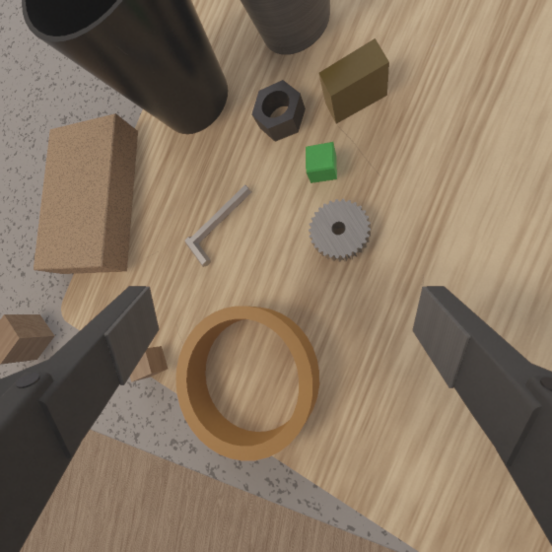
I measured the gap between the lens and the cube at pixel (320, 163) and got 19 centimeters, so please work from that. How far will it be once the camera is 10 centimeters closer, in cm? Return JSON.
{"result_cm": 9}

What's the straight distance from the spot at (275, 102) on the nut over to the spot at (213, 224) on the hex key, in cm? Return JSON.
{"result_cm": 10}

